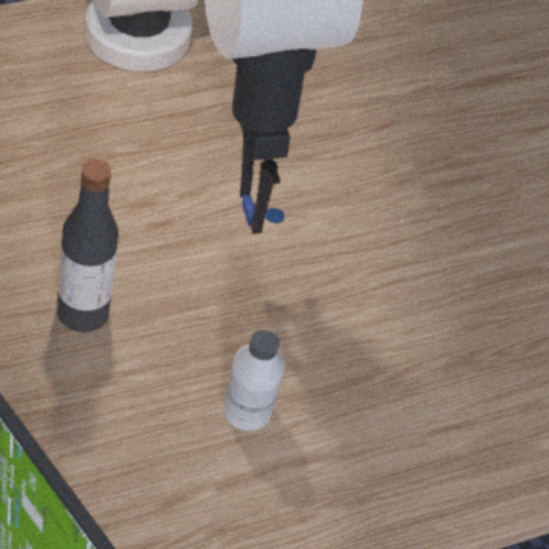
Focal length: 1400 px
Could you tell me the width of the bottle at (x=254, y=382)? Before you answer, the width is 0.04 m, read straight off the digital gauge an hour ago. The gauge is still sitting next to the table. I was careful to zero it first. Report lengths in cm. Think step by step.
Actual span = 4.0 cm (from the question)
No estimate is needed, so the answer is 4.0 cm.
